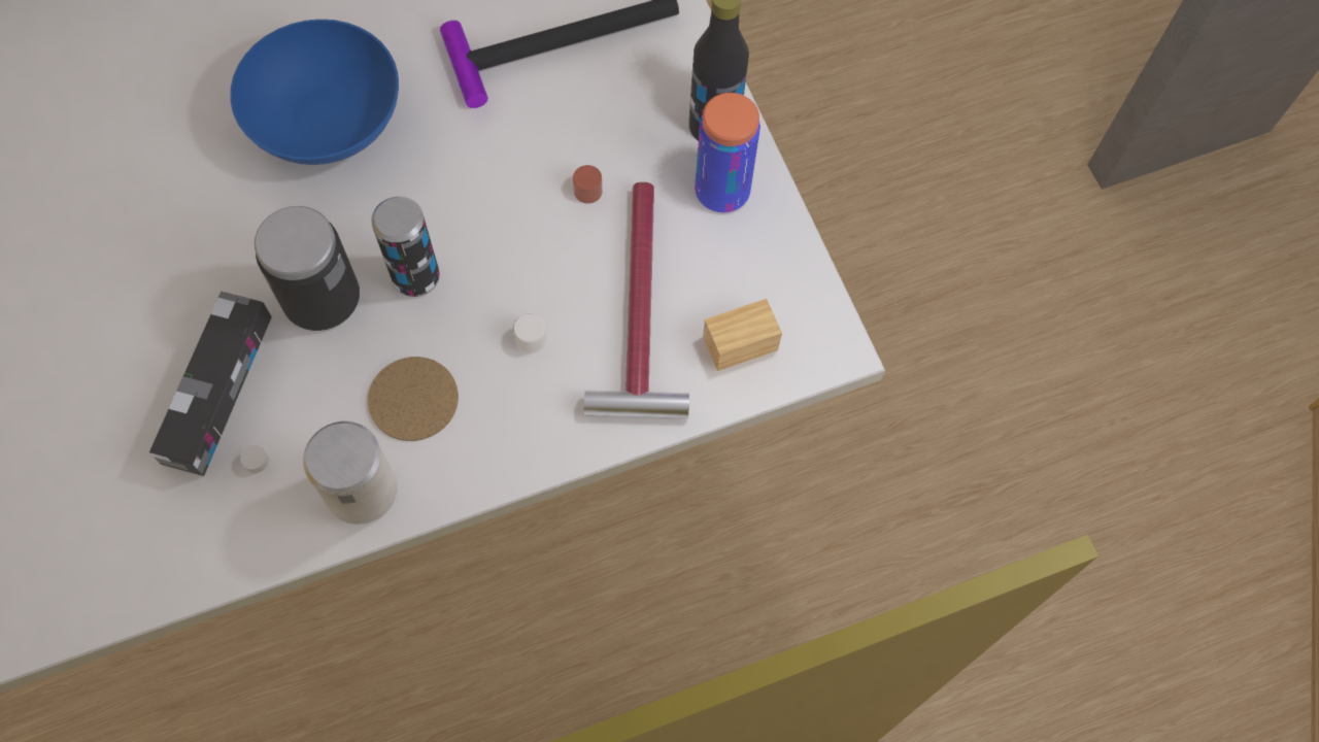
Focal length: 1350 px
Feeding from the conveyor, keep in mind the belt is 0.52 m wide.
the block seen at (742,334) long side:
0.08 m
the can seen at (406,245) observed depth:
1.38 m
